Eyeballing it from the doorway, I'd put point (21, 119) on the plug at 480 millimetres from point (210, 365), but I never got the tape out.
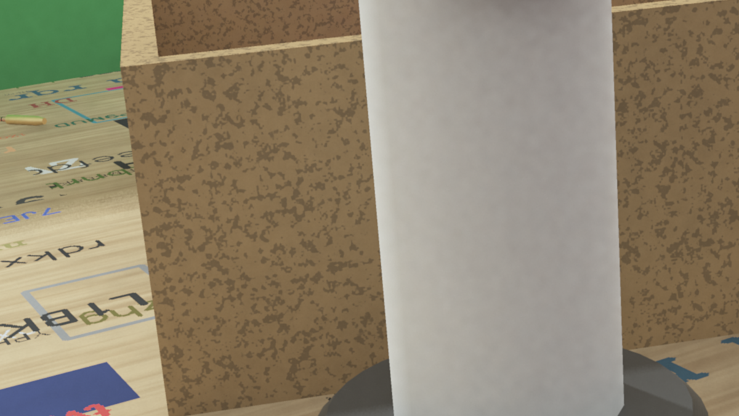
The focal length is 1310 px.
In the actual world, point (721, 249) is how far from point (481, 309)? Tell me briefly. Close to 179 millimetres.
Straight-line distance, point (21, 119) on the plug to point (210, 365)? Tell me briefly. Estimated: 557 millimetres.
